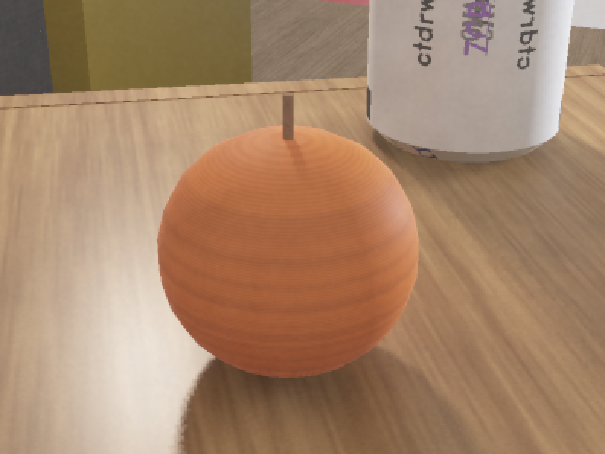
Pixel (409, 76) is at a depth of 13.6 inches.
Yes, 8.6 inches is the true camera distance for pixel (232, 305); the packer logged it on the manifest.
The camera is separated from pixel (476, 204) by 13.2 inches.
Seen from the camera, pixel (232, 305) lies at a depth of 8.6 inches.
